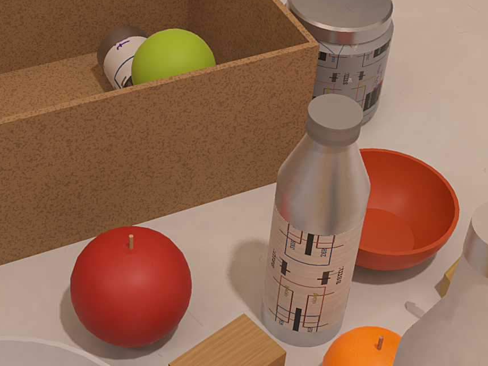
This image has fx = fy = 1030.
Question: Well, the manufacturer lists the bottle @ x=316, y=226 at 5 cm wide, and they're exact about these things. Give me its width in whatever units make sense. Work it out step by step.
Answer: Real size = 5.0 cm (as stated)
There's nothing to calculate: the width is 5.0 cm.
